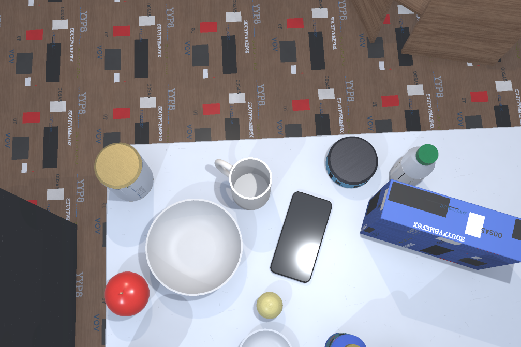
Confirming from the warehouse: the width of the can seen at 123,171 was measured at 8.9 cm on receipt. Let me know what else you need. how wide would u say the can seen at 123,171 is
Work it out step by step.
Actual size = 8.9 cm (from the question)
No estimate is needed, so the answer is 8.9 cm.
